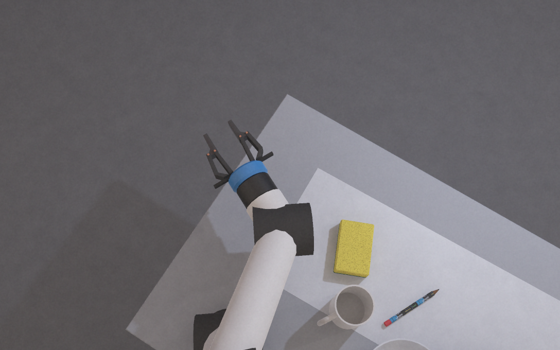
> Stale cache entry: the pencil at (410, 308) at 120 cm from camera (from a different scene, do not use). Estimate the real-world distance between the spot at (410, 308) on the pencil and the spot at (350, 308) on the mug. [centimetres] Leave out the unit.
12.3
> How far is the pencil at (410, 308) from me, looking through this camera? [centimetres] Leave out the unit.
115.4
